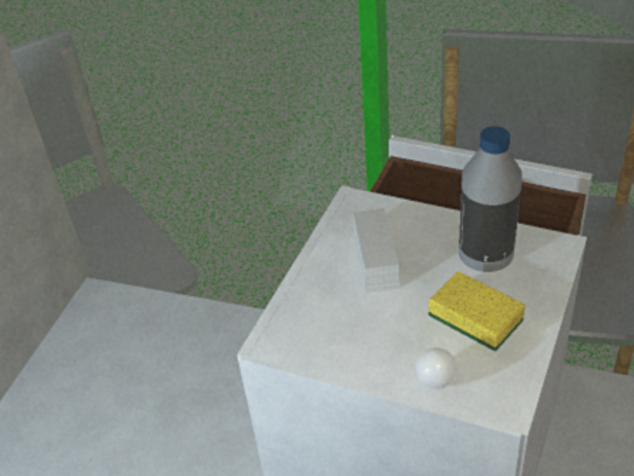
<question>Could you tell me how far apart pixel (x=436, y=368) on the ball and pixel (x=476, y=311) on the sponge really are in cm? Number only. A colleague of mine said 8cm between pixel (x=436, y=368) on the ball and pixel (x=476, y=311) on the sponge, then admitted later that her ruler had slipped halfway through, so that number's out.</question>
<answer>9.4</answer>
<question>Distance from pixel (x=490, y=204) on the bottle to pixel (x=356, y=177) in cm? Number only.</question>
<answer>188.2</answer>
